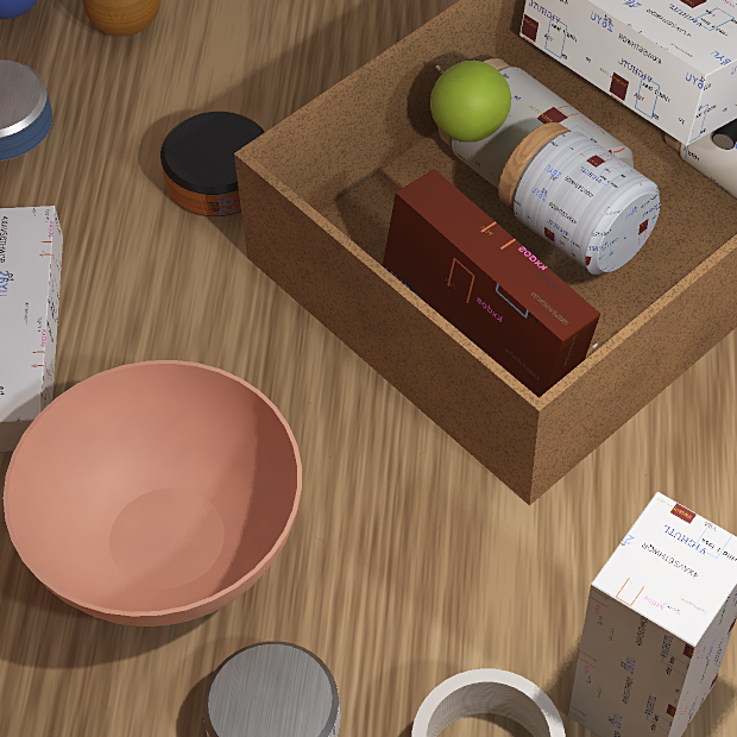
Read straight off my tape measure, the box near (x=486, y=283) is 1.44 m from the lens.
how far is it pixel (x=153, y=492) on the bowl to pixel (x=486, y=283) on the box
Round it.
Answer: ~0.33 m
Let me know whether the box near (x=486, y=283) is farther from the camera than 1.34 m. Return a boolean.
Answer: true
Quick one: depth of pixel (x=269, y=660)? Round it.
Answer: ~1.34 m
